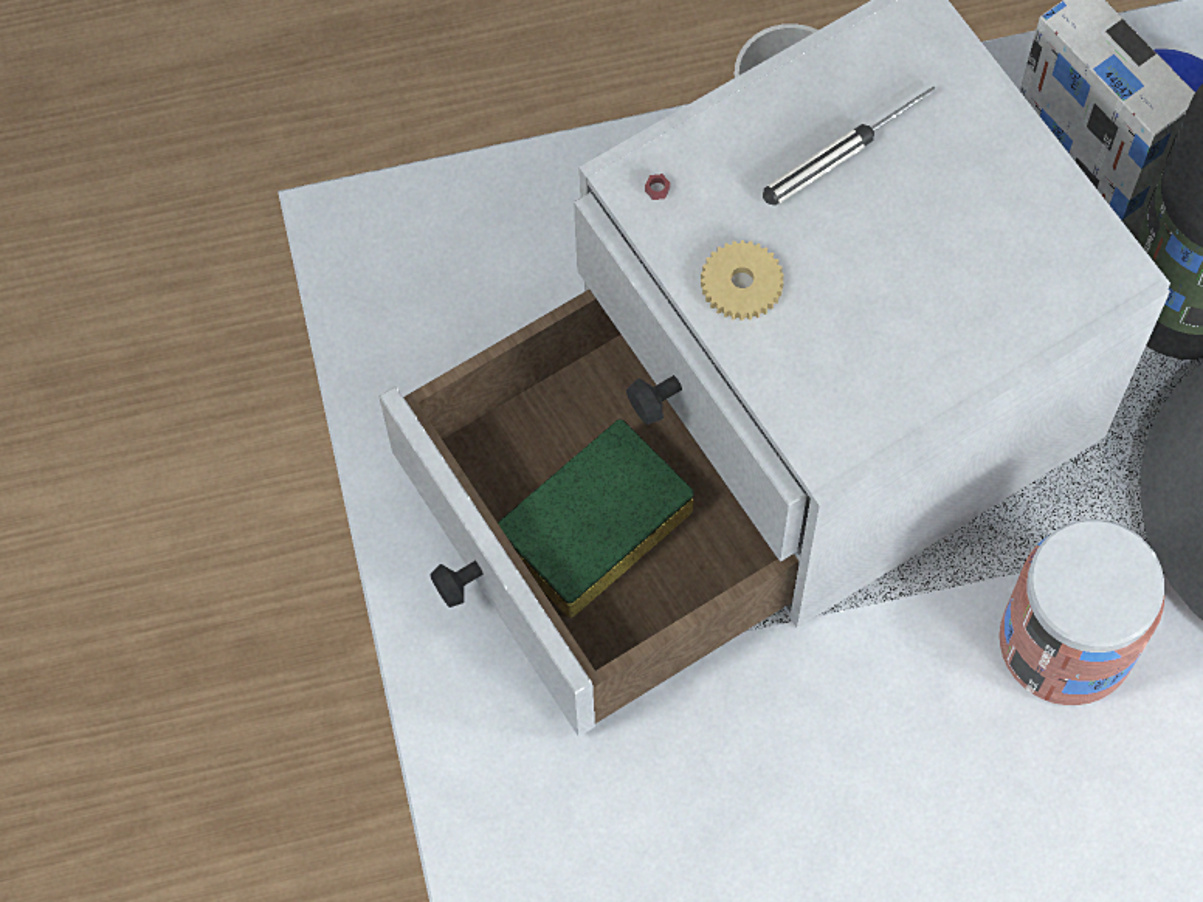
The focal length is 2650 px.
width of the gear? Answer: 0.05 m
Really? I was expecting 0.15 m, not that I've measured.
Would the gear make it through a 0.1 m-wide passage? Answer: yes
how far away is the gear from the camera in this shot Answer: 1.5 m
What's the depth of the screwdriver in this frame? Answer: 1.52 m
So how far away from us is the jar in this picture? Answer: 1.54 m
